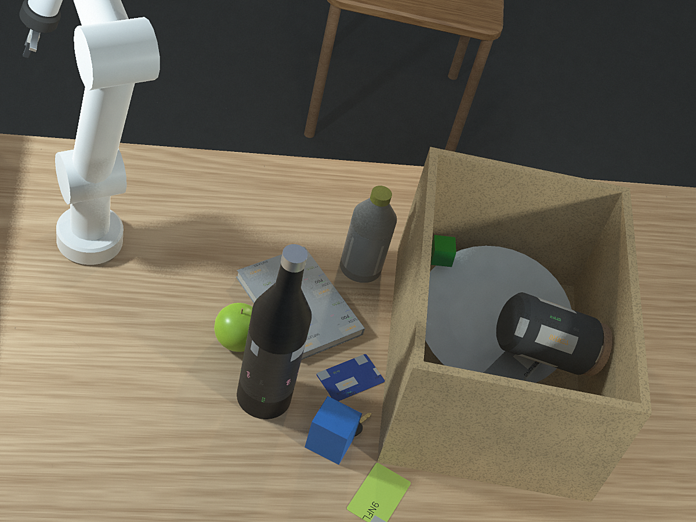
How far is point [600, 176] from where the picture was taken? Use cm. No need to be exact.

about 316 cm

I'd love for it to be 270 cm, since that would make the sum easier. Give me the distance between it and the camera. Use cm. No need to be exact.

about 316 cm

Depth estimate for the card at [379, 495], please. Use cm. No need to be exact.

about 149 cm

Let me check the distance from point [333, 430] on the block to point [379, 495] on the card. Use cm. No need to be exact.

about 11 cm

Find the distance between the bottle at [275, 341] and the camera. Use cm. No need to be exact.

about 141 cm

